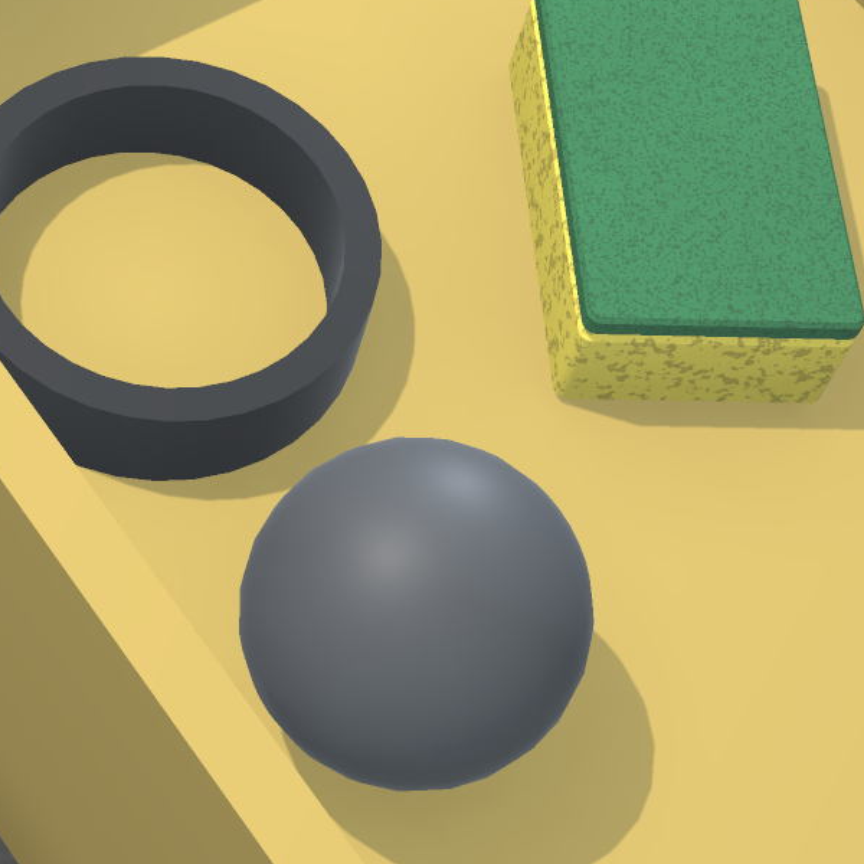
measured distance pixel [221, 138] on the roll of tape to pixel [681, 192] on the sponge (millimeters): 100
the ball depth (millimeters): 467
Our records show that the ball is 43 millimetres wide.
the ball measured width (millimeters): 43
